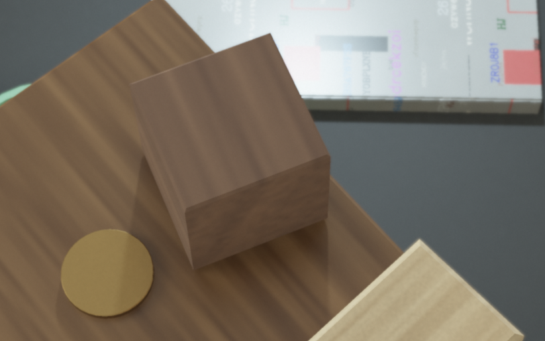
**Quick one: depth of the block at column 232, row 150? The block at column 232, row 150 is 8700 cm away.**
About 30.7 cm, going by the photo. Is 8700 cm a typo?

